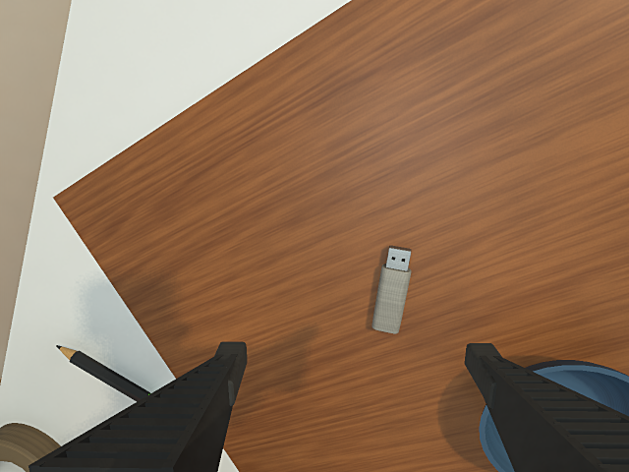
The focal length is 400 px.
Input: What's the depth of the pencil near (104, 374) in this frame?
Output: 306 mm.
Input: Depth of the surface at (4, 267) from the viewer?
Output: 698 mm.
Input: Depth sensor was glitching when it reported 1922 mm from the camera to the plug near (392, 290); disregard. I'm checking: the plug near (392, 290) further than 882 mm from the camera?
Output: No.
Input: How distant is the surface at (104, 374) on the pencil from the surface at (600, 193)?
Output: 342 mm.
